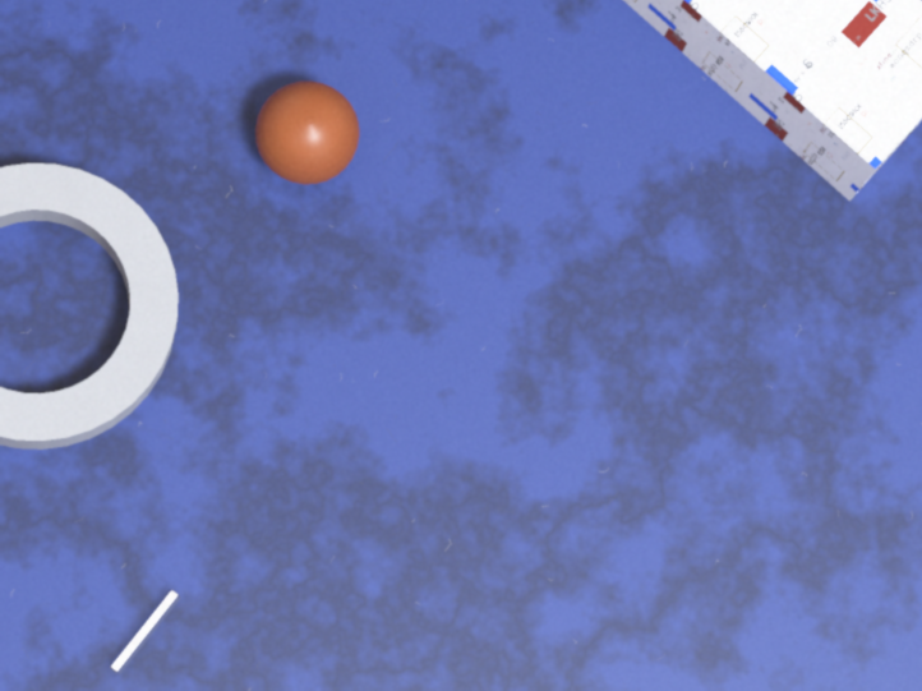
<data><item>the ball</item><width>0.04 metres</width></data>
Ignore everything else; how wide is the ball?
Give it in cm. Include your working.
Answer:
True span = 4.0 cm (from the question)
There's nothing to calculate: the width is 4.0 cm.
